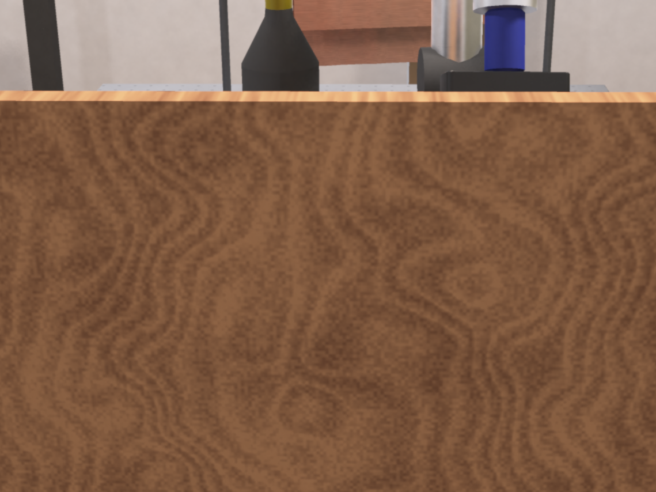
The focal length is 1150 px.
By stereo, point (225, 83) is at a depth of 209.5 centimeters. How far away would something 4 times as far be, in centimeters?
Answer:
838 centimeters
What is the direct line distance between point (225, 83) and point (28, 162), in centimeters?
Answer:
135.9 centimeters
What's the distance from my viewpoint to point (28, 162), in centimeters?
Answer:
75.7 centimeters
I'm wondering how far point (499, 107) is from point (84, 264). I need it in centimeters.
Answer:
29.6 centimeters
